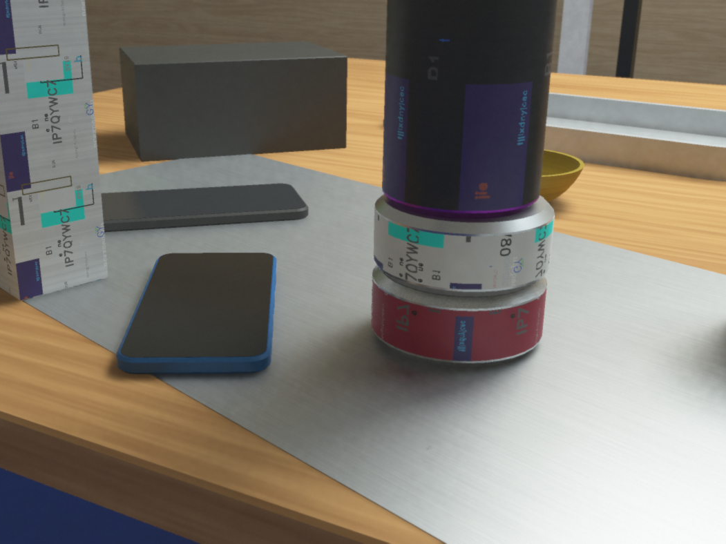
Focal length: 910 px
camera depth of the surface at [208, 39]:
443.5 cm
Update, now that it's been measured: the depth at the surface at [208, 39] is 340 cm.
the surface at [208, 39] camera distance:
340 cm
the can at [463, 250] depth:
30.7 cm
